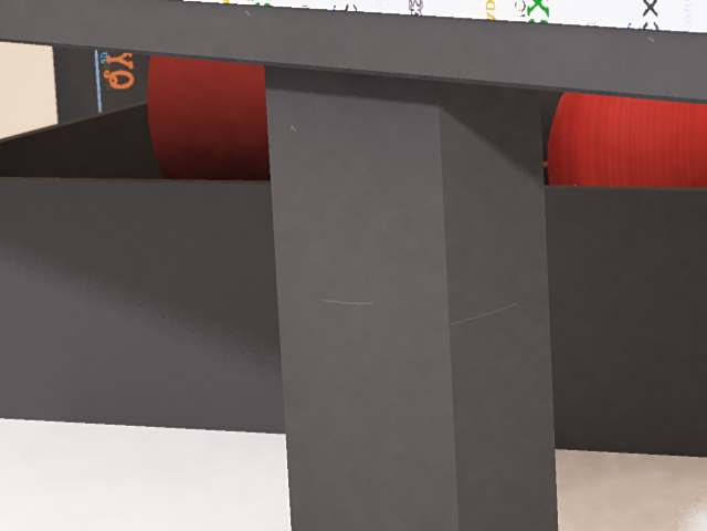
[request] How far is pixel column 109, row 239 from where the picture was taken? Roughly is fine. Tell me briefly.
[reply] Depth: 0.88m.
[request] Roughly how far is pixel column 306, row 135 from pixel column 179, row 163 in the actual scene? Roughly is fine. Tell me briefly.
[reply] Around 0.38m, point to point.
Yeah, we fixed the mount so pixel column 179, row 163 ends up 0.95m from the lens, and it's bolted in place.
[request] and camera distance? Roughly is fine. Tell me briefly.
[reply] The camera is 0.95m from pixel column 179, row 163.
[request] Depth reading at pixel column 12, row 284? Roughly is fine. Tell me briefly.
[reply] Depth: 0.9m.
